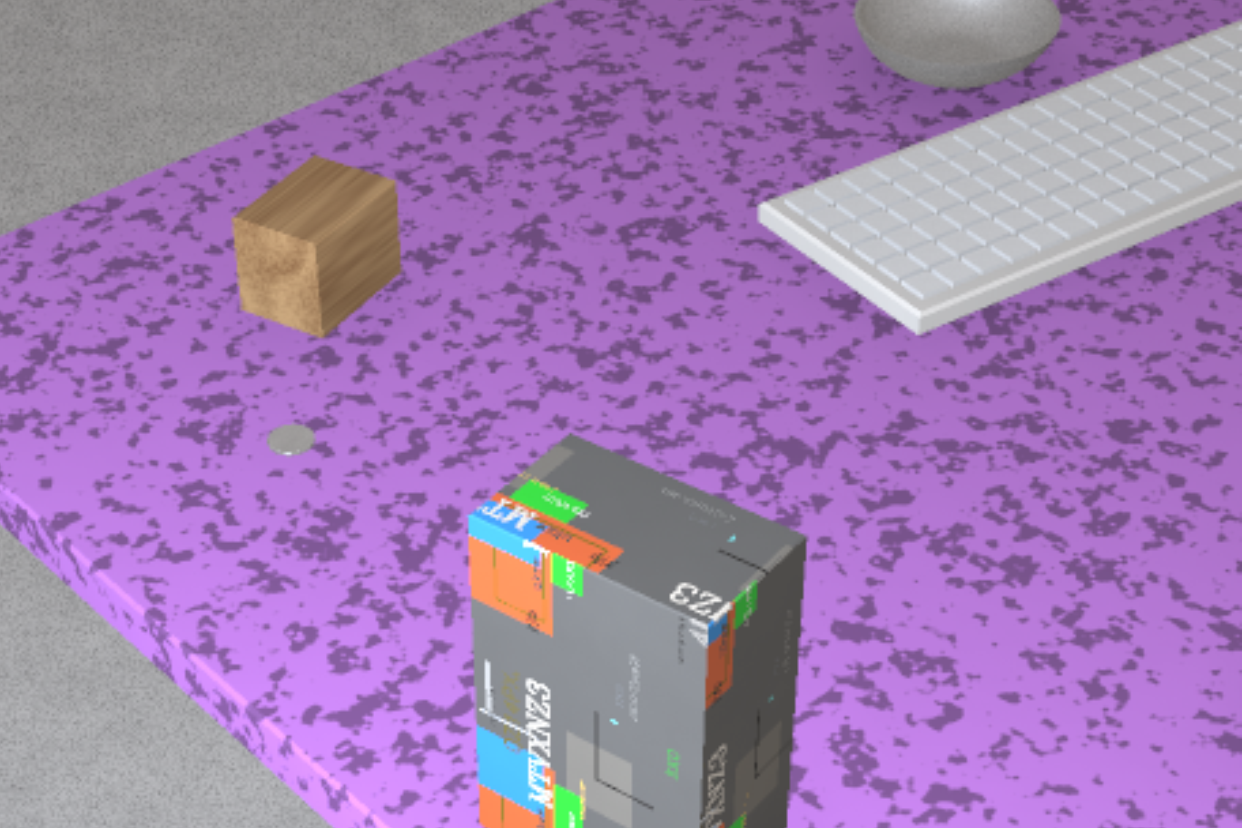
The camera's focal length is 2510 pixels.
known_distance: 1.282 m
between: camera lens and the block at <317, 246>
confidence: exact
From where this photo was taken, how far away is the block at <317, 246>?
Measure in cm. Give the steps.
Distance: about 128.2 cm (as stated)
There's nothing to calculate: the depth is 128.2 cm.
